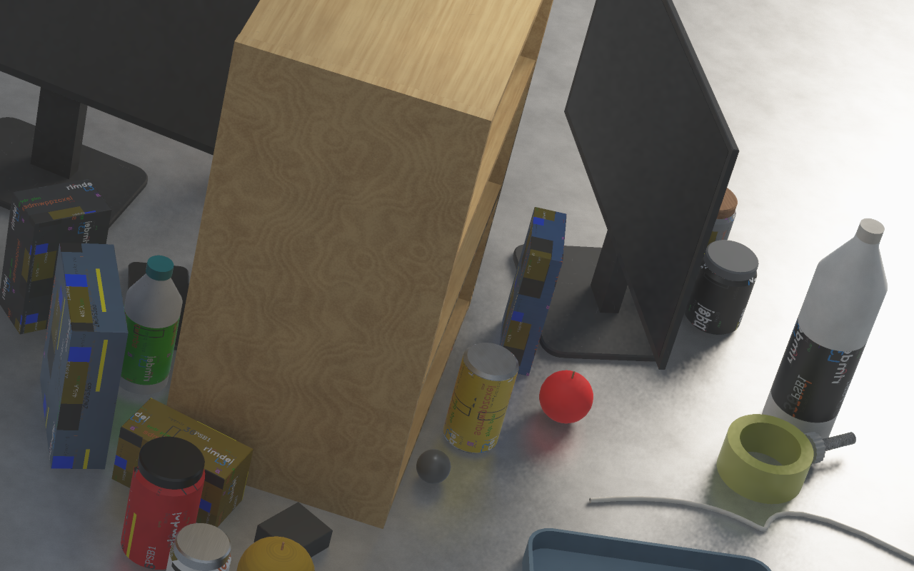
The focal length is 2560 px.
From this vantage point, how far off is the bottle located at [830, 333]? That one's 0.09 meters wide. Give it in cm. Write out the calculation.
True size ≈ 9.0 cm (as stated)
Endpoints: (799, 310), (868, 338)
Size in pixels = √((868 − 799)² + (338 − 310)²) = 74 px
Distance from the camera = focal length × true size ÷ size in pixels = 2560 × 9.0 ÷ 74 = 311.4 cm
